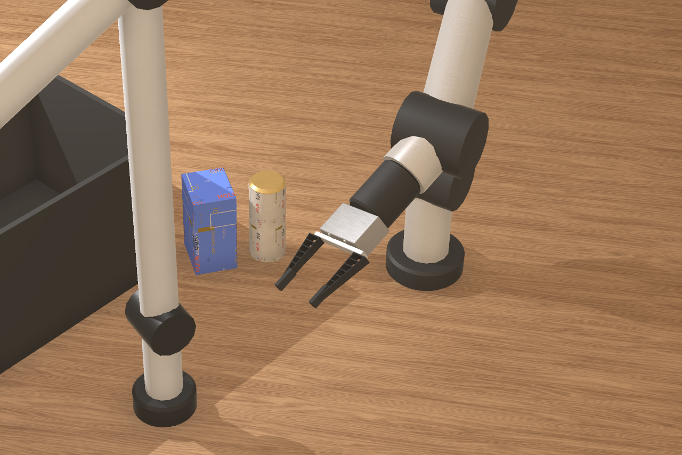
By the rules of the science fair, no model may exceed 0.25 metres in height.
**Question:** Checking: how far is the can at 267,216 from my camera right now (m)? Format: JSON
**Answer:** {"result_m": 2.19}

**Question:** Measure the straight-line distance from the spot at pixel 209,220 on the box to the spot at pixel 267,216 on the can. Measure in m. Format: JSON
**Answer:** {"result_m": 0.08}

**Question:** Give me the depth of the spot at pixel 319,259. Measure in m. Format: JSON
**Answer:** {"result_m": 2.26}

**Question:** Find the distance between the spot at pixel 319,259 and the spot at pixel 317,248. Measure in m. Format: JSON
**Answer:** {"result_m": 0.36}

